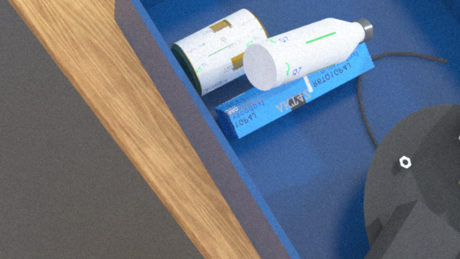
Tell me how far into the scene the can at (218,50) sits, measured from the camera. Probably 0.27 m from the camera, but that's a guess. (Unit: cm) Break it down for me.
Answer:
Real span ≈ 7.3 cm
Edge pixels: (210, 25), (237, 77)
Apparent span = √((237 − 210)² + (77 − 25)²) = 59 px
Focal length ≈ 1240 px
Distance = focal length × real span / apparent span = 1240 × 7.3 / 59 = 153.4 cm
